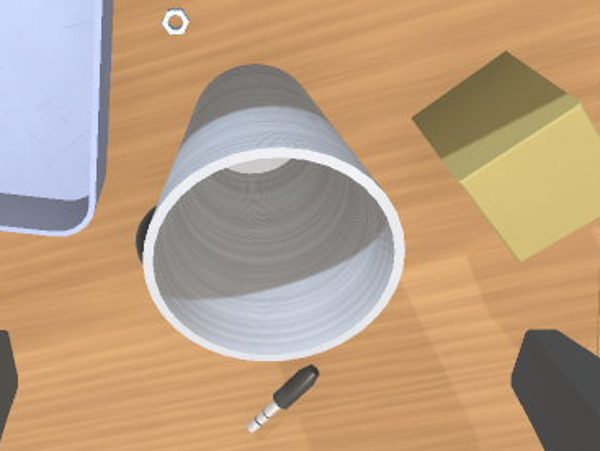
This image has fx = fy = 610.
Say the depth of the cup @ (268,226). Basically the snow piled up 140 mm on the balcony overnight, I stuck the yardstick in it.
256 mm
